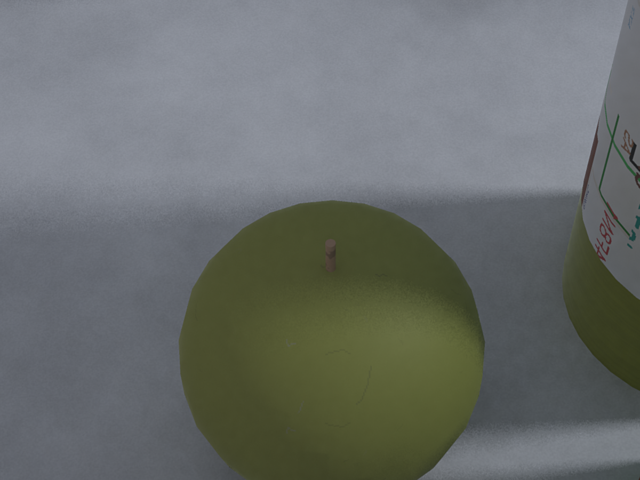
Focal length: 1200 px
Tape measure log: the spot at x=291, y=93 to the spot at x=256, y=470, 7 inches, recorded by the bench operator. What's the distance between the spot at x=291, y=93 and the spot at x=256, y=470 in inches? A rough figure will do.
Measured point to point, the spot at x=291, y=93 and the spot at x=256, y=470 are 7 inches apart.

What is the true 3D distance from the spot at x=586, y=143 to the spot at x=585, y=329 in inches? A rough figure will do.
As the crow flies, the spot at x=586, y=143 to the spot at x=585, y=329 is 3 inches.

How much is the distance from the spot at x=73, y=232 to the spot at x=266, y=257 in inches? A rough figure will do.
The Euclidean distance from the spot at x=73, y=232 to the spot at x=266, y=257 measures 5 inches.

